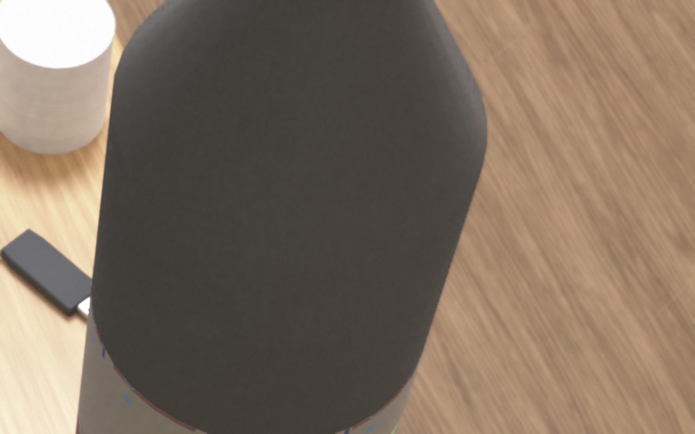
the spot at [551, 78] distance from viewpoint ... 81.5 inches
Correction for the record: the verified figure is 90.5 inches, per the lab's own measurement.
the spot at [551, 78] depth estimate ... 90.5 inches
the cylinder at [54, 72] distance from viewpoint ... 33.6 inches
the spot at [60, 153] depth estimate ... 35.2 inches
